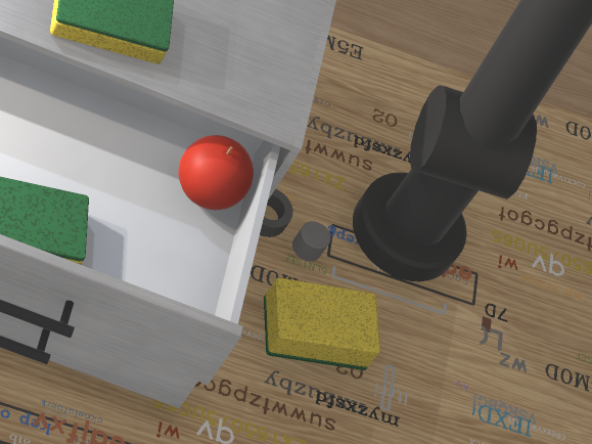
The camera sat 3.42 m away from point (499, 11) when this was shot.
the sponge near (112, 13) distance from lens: 1.91 m
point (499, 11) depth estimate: 3.42 m
